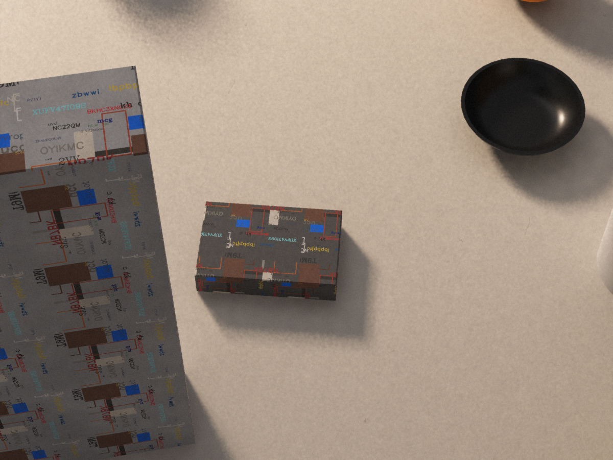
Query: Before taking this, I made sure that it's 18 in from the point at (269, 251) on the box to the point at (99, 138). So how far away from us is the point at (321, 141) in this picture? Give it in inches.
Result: roughly 54.8 in
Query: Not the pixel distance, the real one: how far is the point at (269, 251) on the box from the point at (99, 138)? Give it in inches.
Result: 18 in
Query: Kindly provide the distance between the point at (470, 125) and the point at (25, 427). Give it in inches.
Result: roughly 21.8 in
